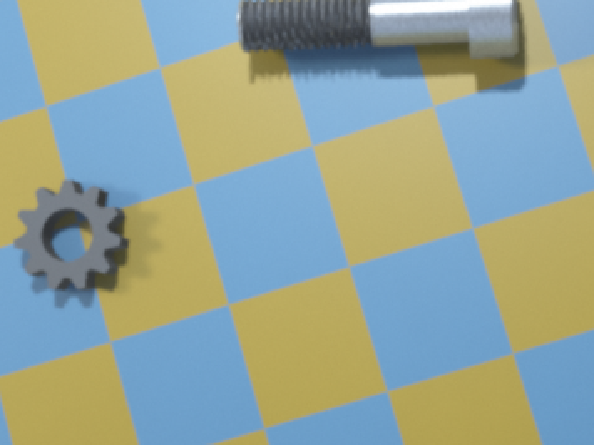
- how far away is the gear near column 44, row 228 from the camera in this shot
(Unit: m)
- It's about 0.4 m away.
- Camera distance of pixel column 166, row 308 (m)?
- Roughly 0.399 m from the viewpoint.
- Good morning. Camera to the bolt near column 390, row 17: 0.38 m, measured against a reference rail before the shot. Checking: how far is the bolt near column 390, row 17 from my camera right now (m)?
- 0.38 m.
